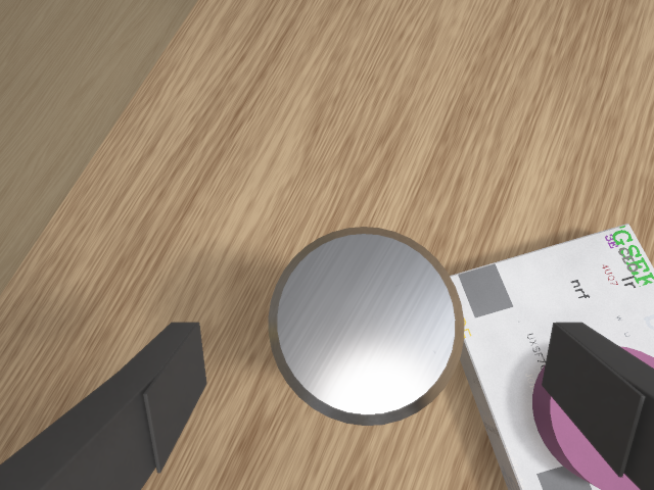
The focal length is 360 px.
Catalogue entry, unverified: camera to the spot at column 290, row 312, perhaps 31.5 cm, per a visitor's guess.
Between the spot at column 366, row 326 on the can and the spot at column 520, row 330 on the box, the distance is 13.1 cm.
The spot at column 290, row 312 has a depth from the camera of 12.2 cm.
